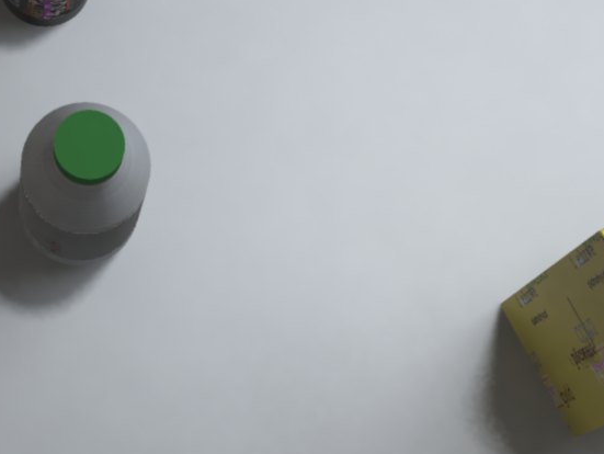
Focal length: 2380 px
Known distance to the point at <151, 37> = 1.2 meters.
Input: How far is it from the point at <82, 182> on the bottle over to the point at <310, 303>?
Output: 0.181 meters
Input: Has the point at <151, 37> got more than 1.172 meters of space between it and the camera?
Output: yes
